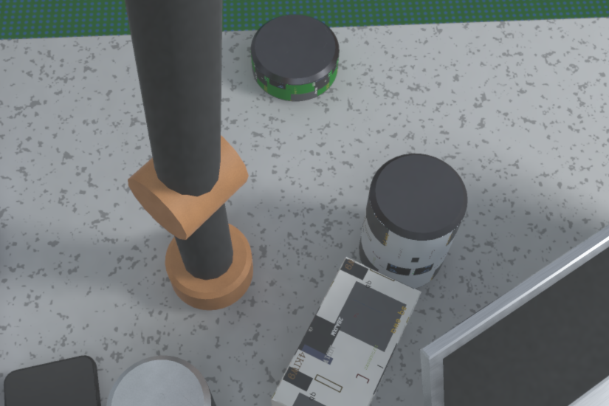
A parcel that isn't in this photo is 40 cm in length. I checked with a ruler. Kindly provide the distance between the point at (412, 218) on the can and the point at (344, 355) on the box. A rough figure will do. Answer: 11 cm
